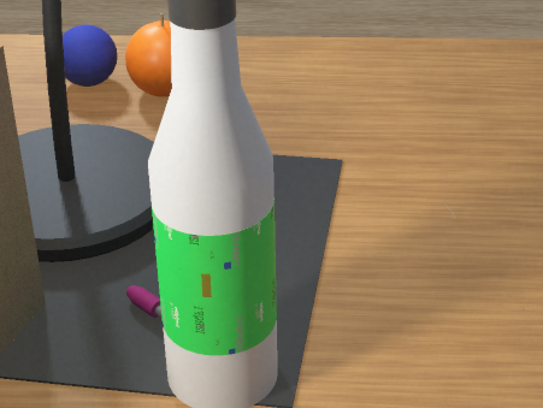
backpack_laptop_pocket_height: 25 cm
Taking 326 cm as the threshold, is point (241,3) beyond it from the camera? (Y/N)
N.
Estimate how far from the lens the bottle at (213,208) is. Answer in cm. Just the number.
52.1
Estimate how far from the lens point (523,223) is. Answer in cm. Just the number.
73.2
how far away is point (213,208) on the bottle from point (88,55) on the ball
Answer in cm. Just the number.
37.7
